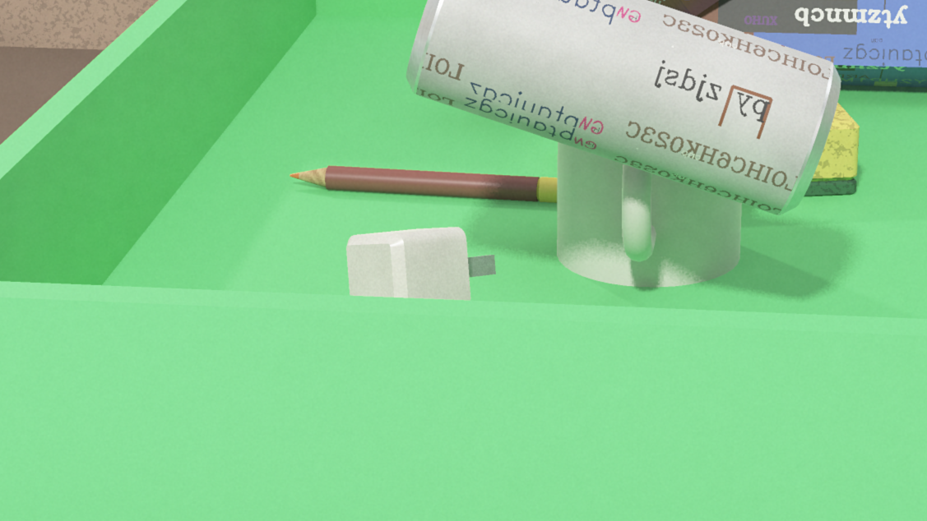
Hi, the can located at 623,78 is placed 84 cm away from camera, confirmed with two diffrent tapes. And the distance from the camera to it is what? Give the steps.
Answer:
Distance = 84.0 cm (as stated)
No estimate is needed, so the answer is 84.0 cm.
